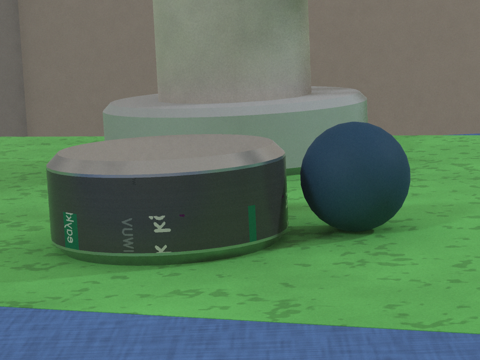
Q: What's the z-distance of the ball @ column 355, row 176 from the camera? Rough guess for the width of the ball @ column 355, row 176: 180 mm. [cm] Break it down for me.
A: True size ~ 3.9 cm
Edge pixels: (300, 176), (409, 176)
Apparent size = 409 - 300 = 109 px
Focal length ~ 1260 px
Depth = focal length * true size / apparent size = 1260 * 3.9 / 109 = 45.1 cm
